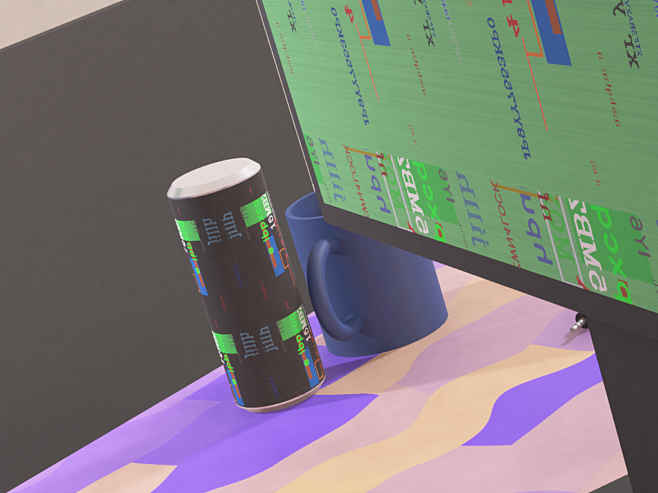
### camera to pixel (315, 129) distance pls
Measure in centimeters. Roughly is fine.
about 82 centimeters

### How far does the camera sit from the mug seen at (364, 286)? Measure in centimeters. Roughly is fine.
about 102 centimeters

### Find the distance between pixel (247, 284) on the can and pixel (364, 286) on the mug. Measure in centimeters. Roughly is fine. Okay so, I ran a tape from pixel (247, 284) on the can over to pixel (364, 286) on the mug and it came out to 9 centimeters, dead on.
9 centimeters

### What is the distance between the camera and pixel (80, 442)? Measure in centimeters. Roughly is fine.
about 154 centimeters

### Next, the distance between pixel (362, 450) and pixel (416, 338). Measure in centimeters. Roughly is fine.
about 16 centimeters

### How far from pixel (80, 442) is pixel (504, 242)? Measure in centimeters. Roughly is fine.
about 87 centimeters

